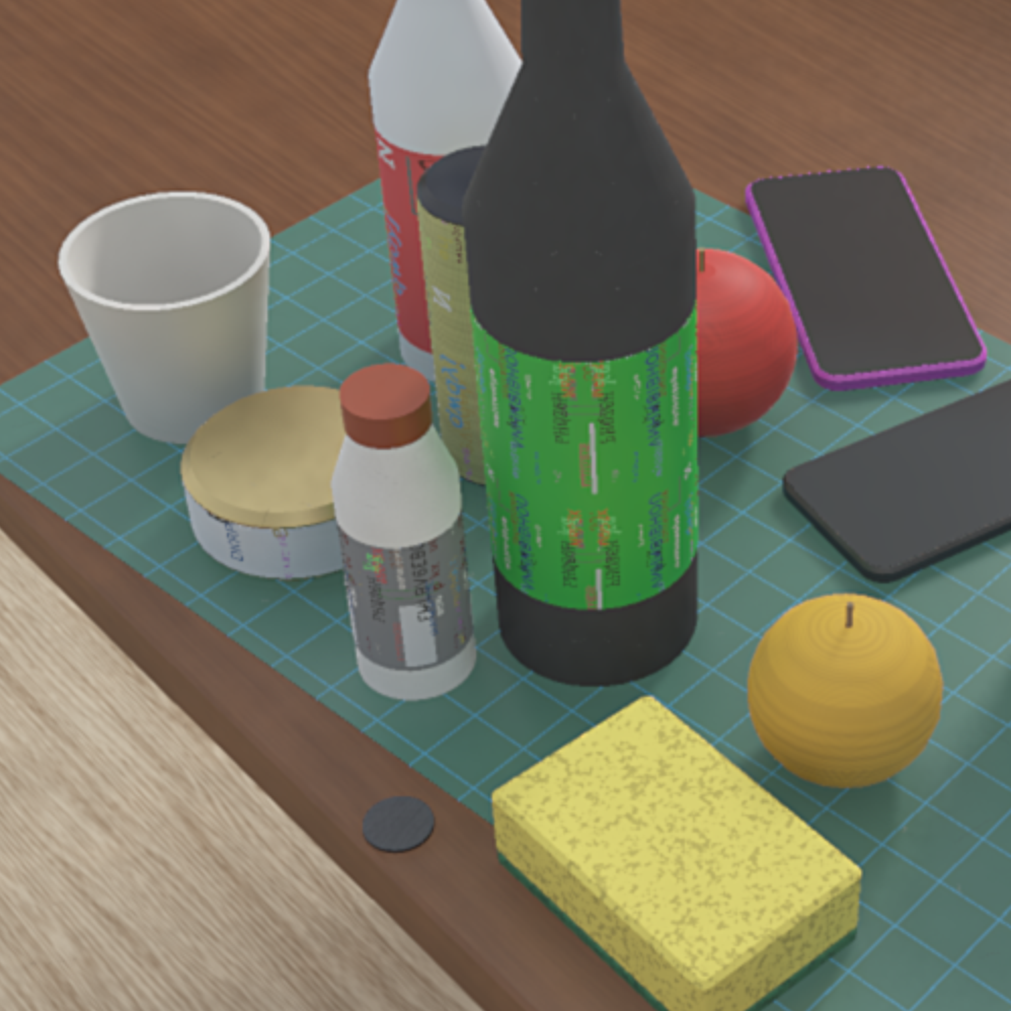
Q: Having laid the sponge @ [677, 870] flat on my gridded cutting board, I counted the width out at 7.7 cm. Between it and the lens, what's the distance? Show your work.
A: Physical span = 7.7 cm (as stated)
Edge pixels: (594, 950), (753, 781)
Apparent span = √((753 - 594)² + (950 - 781)²) = 232 px
Focal length ≈ 2210 px
Distance from the camera = focal length × physical span / apparent span = 2210 × 7.7 / 232 = 73.3 cm
